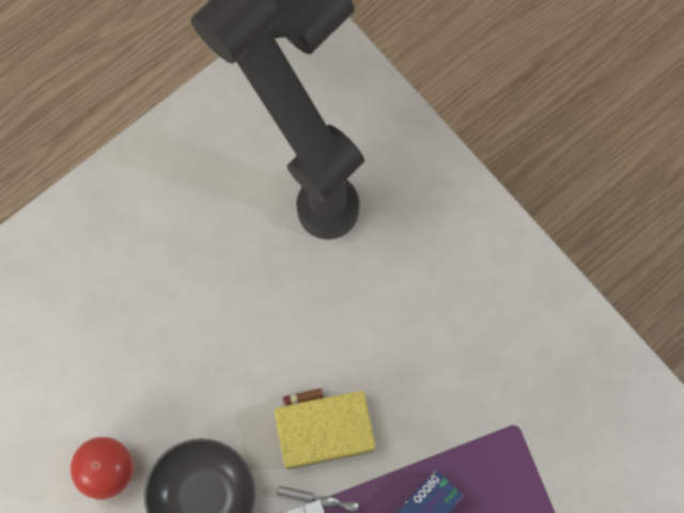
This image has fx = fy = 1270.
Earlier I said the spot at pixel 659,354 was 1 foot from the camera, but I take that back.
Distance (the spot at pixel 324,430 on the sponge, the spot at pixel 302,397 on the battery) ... 0.2 feet
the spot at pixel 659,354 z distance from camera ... 7.4 feet
